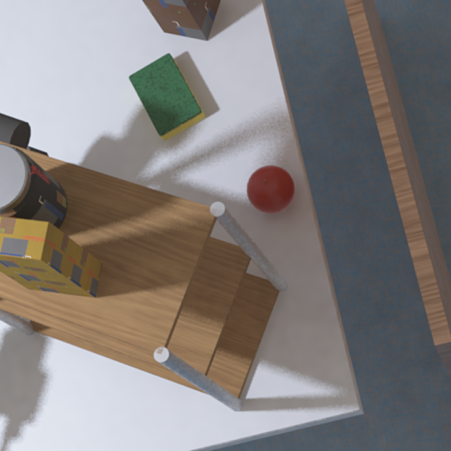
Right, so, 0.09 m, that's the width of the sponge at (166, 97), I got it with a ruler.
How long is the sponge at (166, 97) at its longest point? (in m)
0.14 m.

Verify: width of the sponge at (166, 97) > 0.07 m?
Yep.

